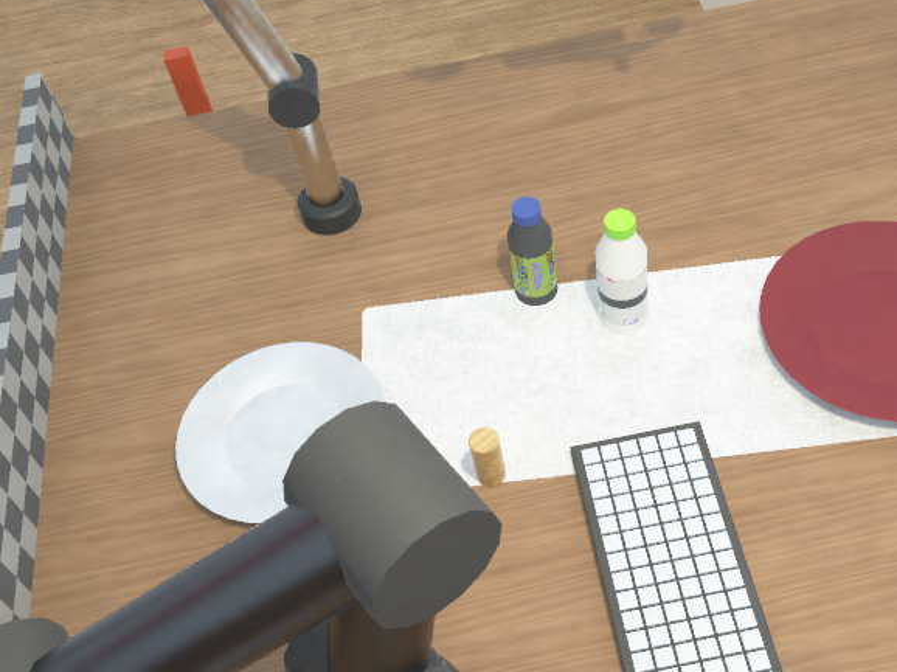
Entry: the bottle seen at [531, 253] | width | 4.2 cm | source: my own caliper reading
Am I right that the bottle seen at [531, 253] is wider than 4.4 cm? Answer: no
